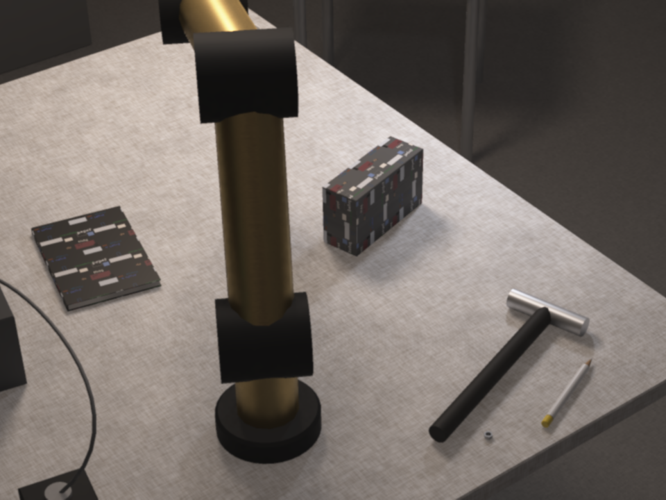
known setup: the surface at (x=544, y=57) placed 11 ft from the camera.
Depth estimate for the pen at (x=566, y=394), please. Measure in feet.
The pen at (x=566, y=394) is at a depth of 5.2 ft.

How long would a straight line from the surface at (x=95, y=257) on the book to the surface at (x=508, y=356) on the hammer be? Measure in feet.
In the real scene, the surface at (x=95, y=257) on the book and the surface at (x=508, y=356) on the hammer are separated by 1.8 ft, point to point.

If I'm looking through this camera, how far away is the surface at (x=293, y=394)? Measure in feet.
Along the camera's viewing axis, the surface at (x=293, y=394) is 5 ft out.

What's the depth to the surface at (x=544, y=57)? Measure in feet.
Along the camera's viewing axis, the surface at (x=544, y=57) is 11 ft out.

